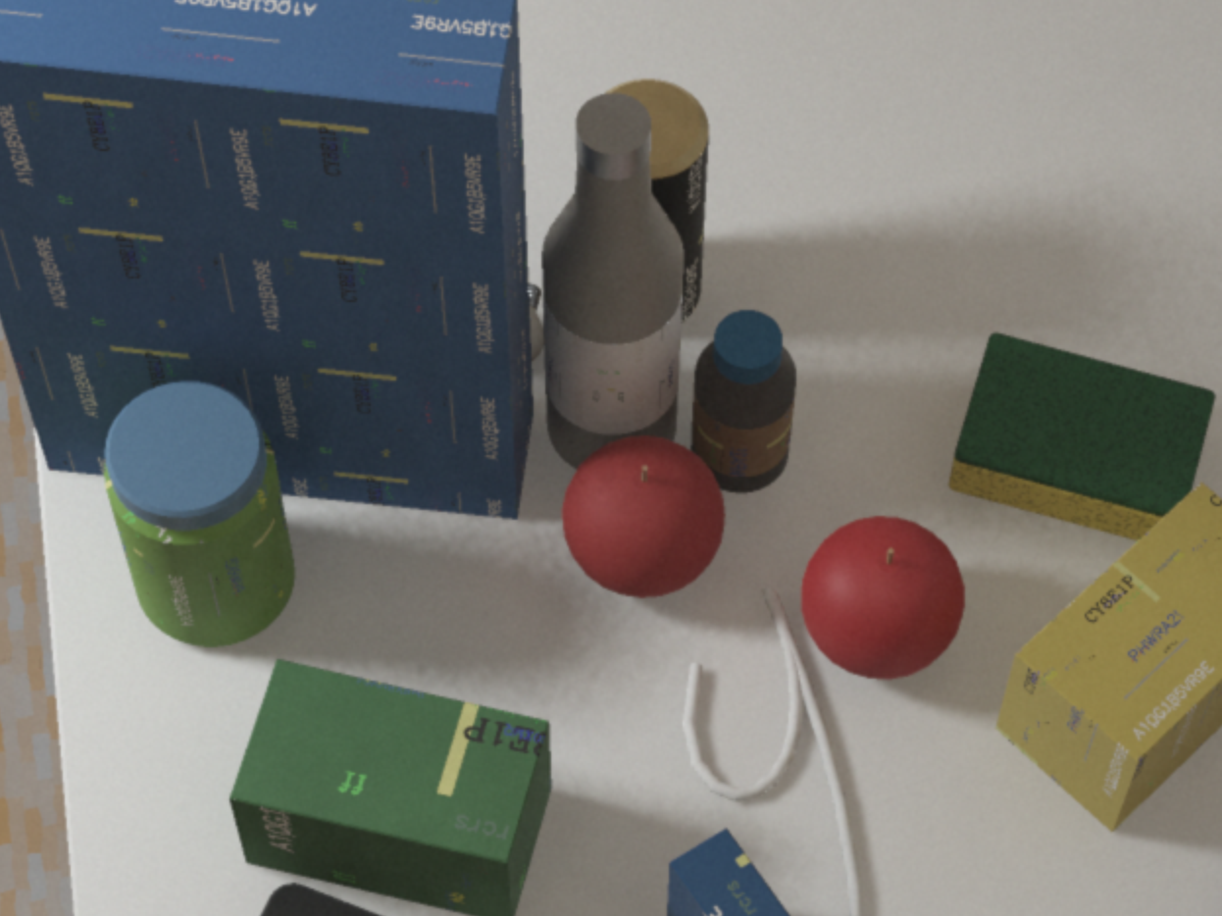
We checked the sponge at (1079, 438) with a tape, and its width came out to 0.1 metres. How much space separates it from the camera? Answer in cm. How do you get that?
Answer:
Actual span = 10.0 cm (given)
Opposite edges: (968, 410), (1195, 471)
Apparent span = sqrt((1195 - 968)^2 + (471 - 410)^2) = 235 px
Focal length ≈ 3100 px
Distance = focal length * actual span / apparent span = 3100 * 10.0 / 235 = 131.9 cm
